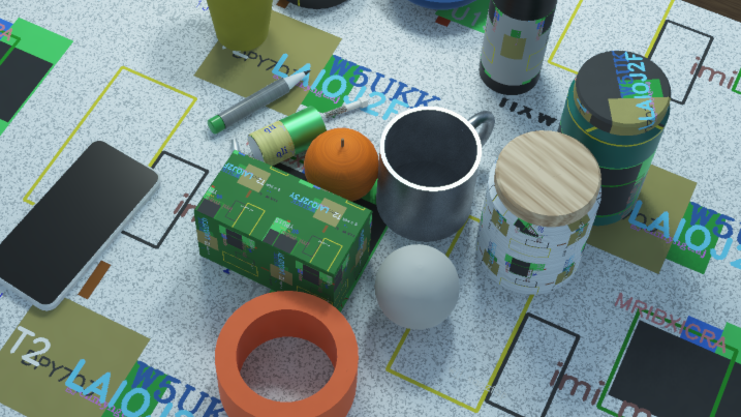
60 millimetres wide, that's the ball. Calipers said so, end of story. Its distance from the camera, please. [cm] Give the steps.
True size ≈ 6.0 cm, as given
Endpoints: (375, 287), (459, 287)
Apparent size = 459 − 375 = 84 px
Focal length ≈ 1350 px
Distance from the camera = focal length × true size / apparent size = 1350 × 6.0 / 84 = 96.4 cm
